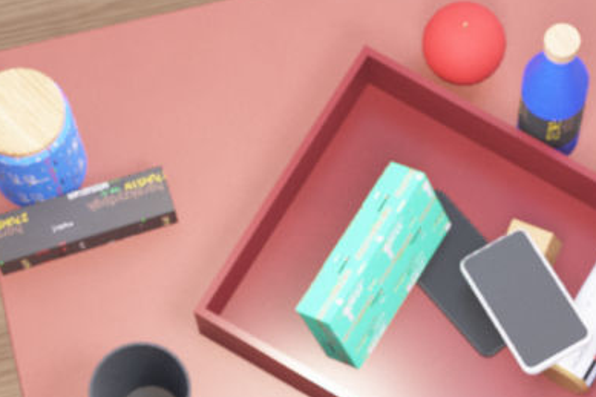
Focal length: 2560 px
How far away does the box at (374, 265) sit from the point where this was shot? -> 2.29 m
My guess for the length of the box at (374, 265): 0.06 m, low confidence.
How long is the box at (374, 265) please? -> 0.18 m
